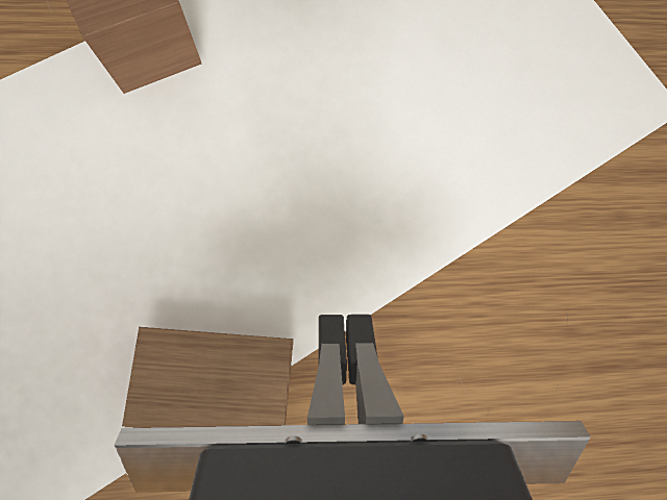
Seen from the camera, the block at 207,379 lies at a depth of 21 cm.
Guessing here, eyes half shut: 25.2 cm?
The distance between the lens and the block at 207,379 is 21 cm.
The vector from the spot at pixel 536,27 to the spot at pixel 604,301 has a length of 19 cm.
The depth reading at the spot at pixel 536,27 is 29.5 cm.
